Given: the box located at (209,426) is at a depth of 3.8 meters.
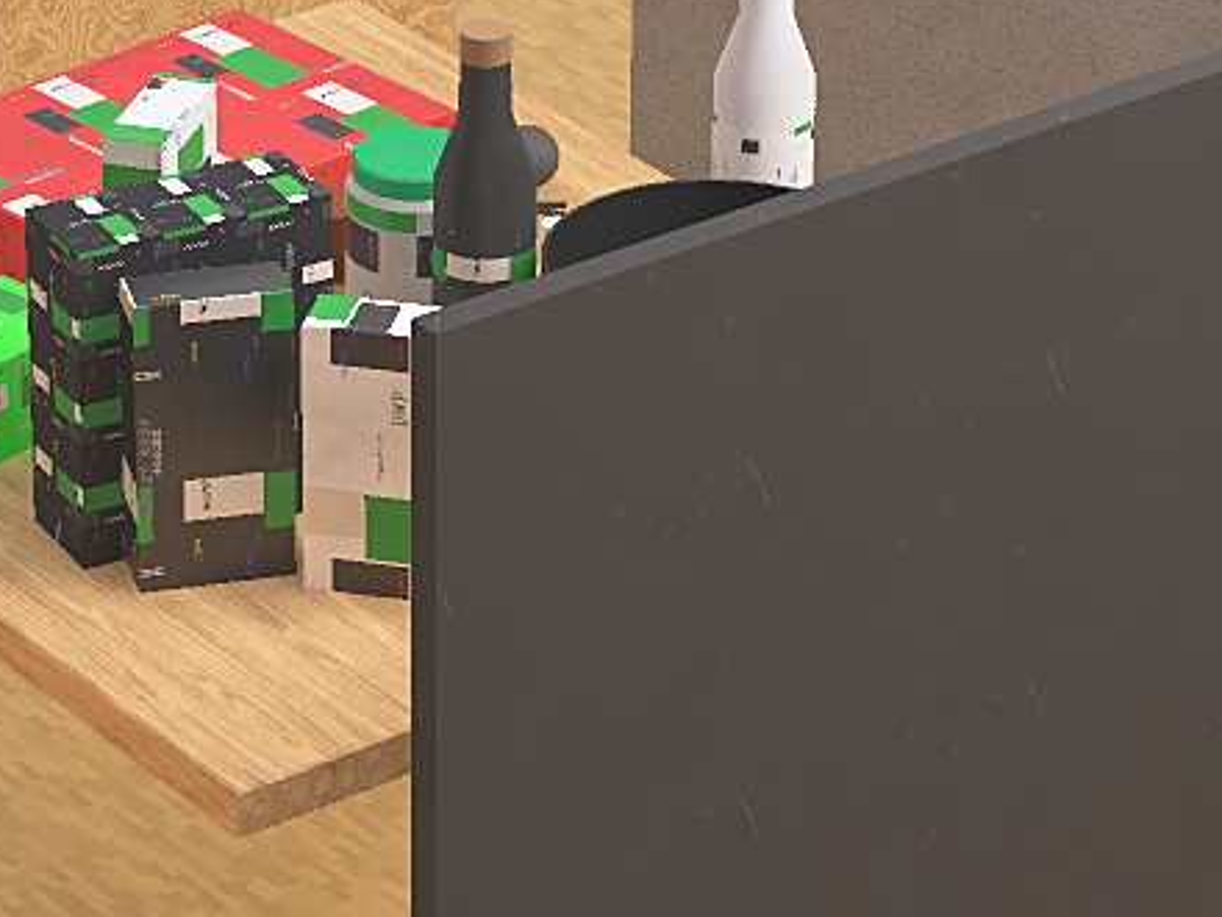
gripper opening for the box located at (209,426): 0.1 meters.
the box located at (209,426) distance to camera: 3.8 meters.
